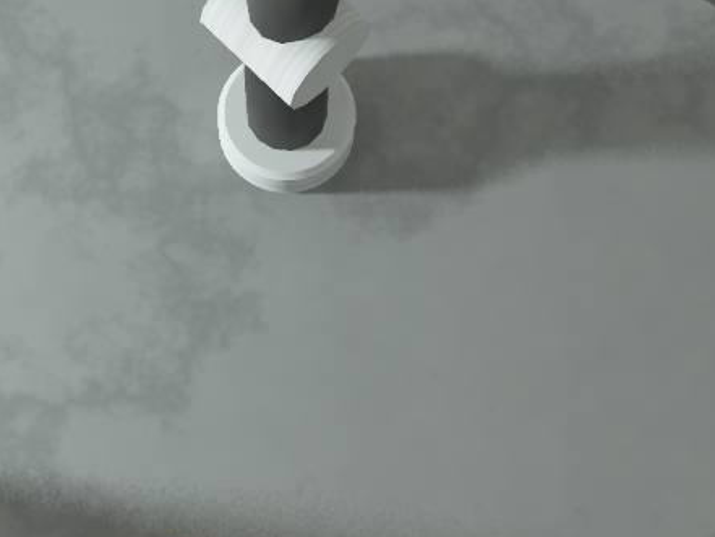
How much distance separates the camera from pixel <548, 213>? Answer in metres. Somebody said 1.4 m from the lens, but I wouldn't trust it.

1.69 m.

